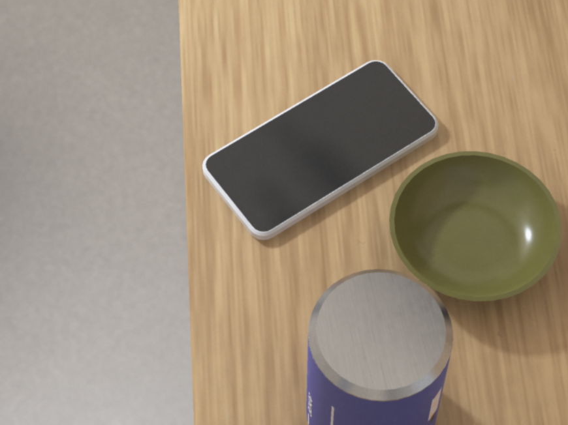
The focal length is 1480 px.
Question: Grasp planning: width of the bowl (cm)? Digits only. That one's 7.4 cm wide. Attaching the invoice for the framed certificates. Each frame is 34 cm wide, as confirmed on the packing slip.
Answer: 7.4

